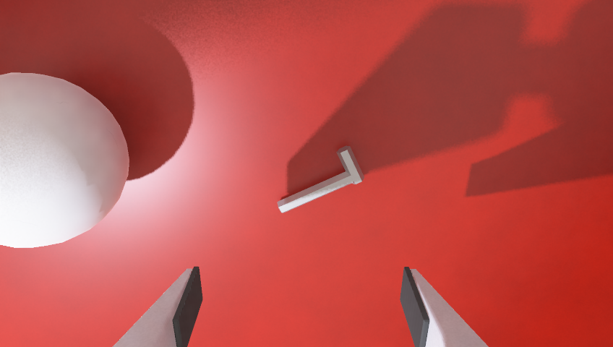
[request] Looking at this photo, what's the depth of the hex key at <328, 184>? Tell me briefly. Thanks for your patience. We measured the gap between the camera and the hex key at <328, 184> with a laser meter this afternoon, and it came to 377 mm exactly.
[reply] From what you told me, 377 mm.
